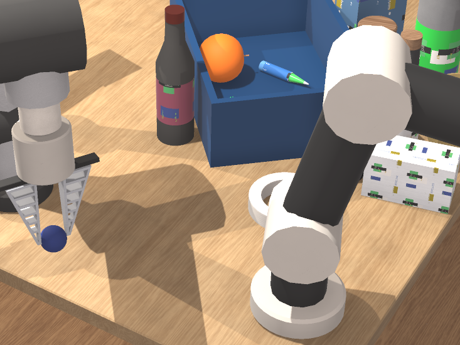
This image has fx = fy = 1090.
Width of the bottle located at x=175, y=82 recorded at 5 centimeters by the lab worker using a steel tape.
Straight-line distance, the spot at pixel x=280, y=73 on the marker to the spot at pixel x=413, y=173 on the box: 32 centimeters.
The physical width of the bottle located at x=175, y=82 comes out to 5 centimeters.
